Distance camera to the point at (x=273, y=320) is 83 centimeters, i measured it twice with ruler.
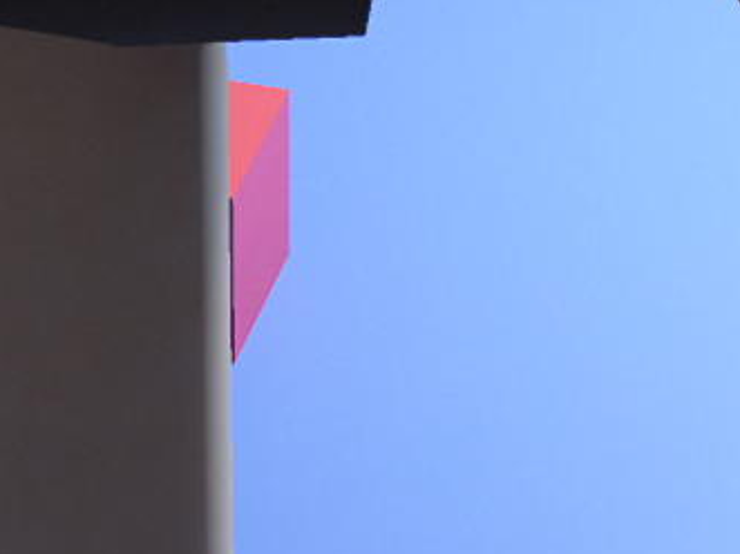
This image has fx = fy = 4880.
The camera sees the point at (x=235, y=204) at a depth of 80.3 centimeters.
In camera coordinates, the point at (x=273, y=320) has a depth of 83 centimeters.
